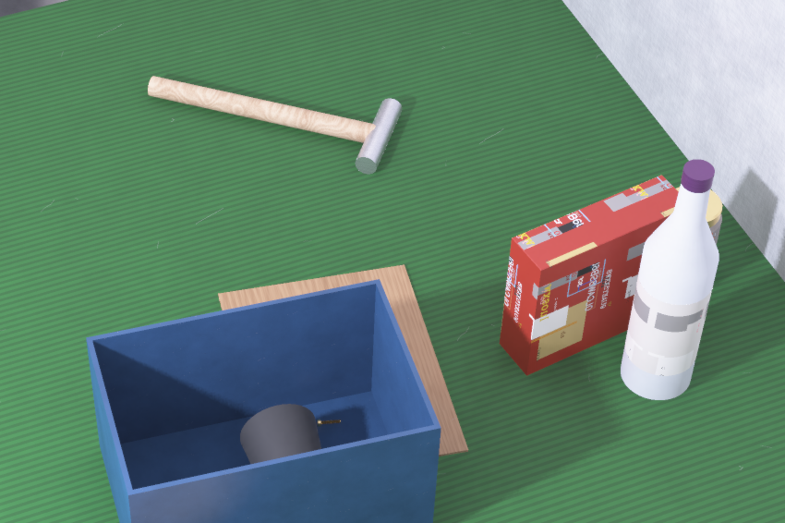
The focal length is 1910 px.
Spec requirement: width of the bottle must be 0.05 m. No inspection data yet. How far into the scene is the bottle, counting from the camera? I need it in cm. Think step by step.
Physical size ~ 7.5 cm
Edge pixels: (639, 270), (712, 287)
Apparent size = sqrt((712 - 639)**2 + (287 - 270)**2) = 75 px
Distance = focal length * physical size / apparent size = 1910 * 7.5 / 75 = 191.0 cm
